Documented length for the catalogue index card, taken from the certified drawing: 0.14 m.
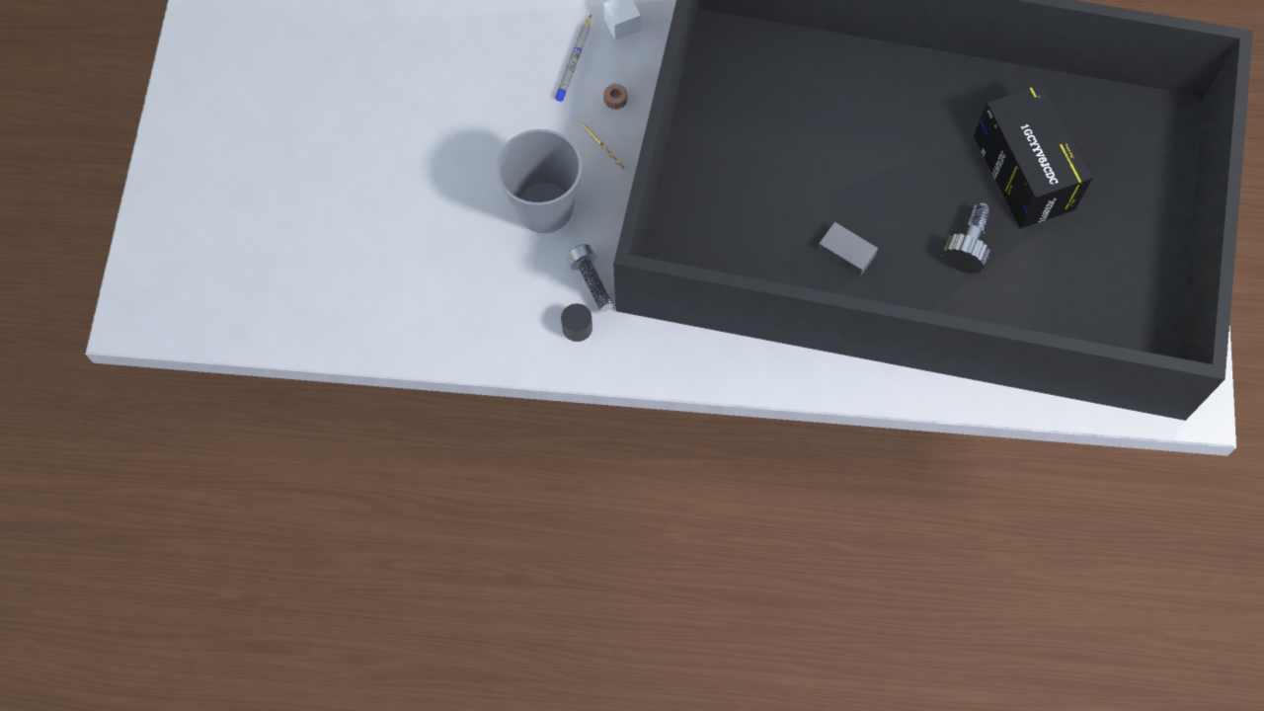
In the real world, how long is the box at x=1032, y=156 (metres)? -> 0.14
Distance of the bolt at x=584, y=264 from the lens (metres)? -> 1.67
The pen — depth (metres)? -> 1.78
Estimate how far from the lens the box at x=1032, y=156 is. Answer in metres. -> 1.65
